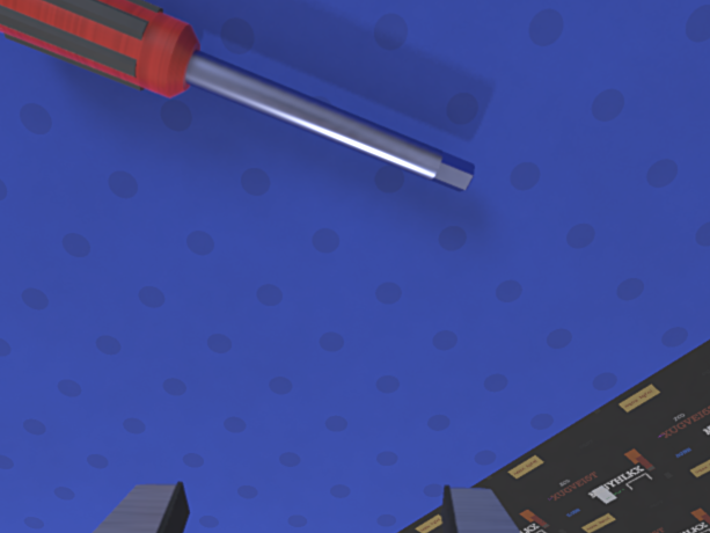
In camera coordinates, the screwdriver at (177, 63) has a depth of 12.1cm.
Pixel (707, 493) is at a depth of 115.9cm.
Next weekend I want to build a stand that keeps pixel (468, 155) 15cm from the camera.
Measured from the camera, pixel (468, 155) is 14.9cm away.
